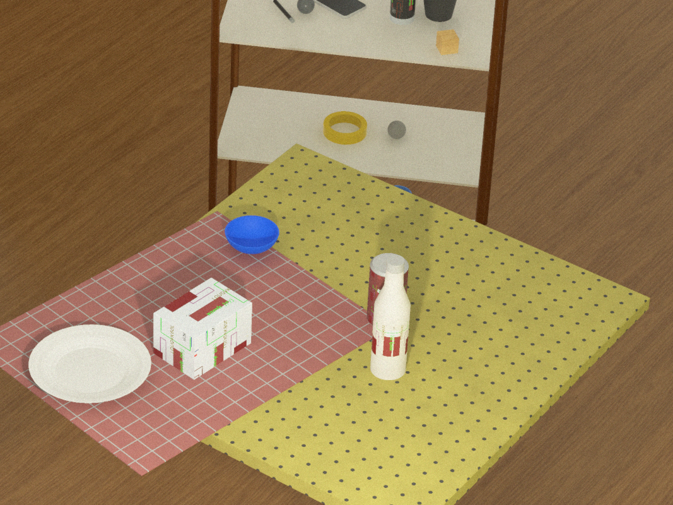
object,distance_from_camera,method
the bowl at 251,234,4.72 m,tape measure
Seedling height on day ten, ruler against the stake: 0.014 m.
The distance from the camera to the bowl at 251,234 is 4.72 m.
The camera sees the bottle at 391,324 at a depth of 4.35 m.
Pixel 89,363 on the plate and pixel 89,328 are 0.08 m apart.
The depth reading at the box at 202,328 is 4.37 m.
